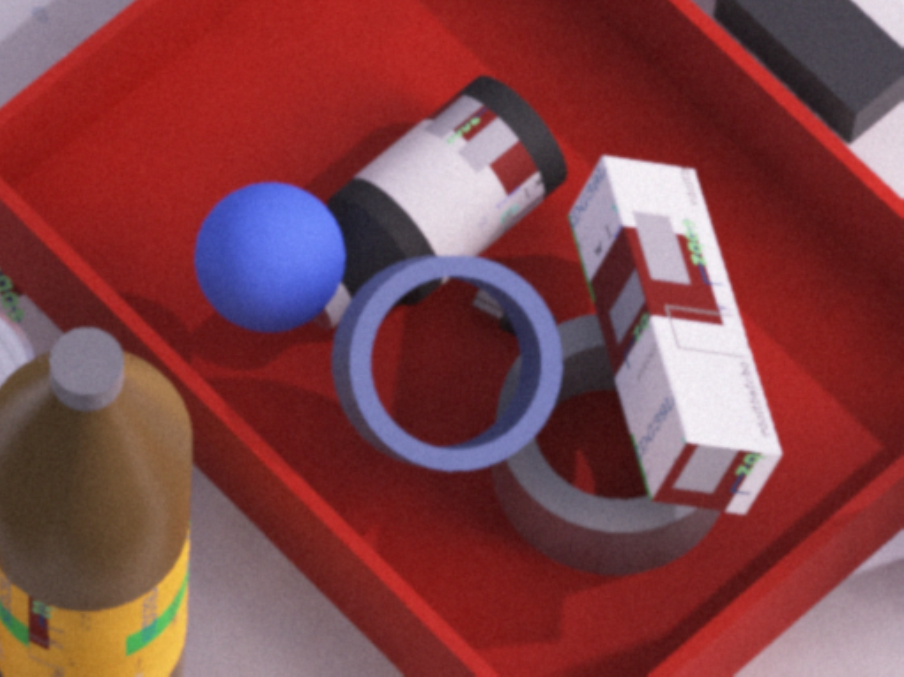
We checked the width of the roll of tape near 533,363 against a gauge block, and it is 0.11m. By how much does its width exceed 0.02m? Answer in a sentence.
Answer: That comes to 0.09m.
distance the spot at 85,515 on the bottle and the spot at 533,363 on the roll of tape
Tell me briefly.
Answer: 0.32m
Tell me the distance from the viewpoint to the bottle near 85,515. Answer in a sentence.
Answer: That's 3.19m.
